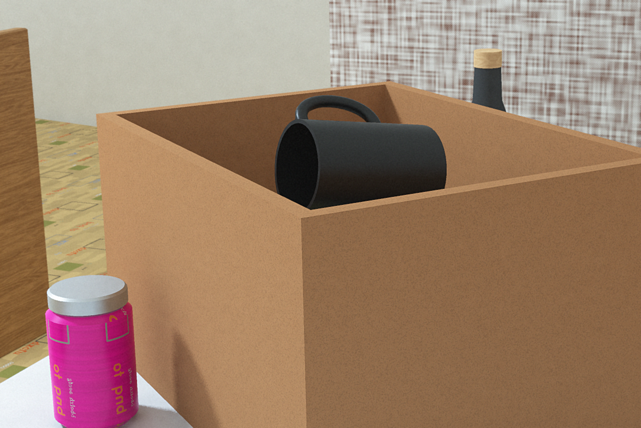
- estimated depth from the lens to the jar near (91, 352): 96.9 cm
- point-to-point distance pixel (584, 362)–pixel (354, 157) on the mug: 22.3 cm
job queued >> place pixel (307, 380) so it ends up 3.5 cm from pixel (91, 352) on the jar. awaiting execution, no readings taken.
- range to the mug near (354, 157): 93.3 cm
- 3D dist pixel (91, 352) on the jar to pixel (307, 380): 24.2 cm
